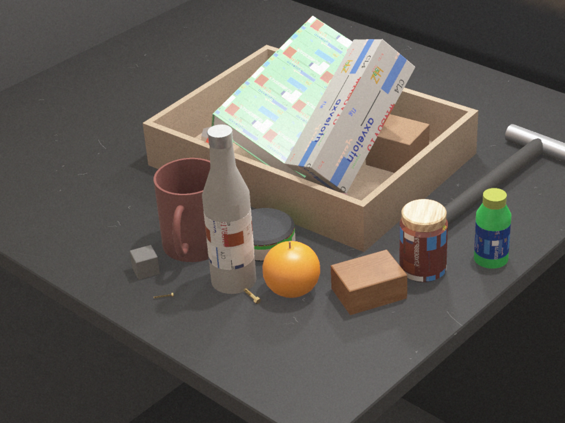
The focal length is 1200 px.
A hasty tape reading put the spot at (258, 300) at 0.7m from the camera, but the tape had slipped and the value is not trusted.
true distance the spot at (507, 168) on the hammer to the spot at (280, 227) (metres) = 0.4
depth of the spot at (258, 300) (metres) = 1.6
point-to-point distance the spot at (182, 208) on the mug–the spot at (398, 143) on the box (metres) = 0.4
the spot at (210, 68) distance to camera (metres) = 2.1
